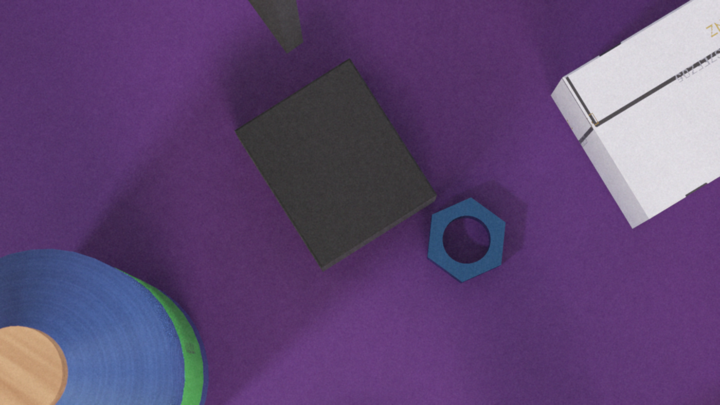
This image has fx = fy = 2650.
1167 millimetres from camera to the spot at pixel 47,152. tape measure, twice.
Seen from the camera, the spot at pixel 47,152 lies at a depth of 1167 millimetres.
